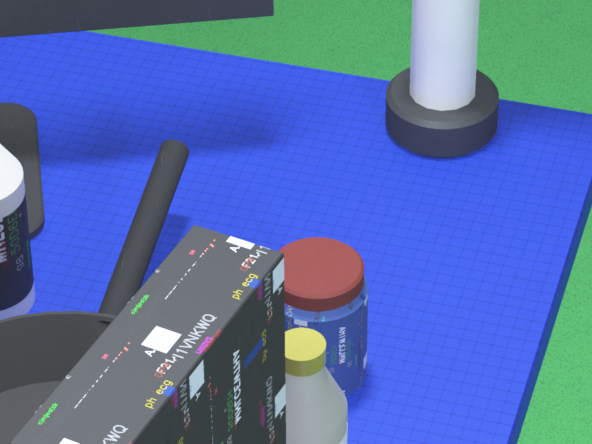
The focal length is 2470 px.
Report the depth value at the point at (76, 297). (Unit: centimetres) Roughly 179 cm from the viewpoint.
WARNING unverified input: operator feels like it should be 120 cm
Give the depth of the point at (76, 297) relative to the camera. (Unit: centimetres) It's 179 cm away.
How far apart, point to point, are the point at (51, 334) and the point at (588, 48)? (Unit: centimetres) Roughly 155 cm.
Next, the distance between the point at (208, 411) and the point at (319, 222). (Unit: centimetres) Estimated: 54 cm.
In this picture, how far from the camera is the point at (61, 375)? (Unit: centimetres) The point at (61, 375) sits about 172 cm away.
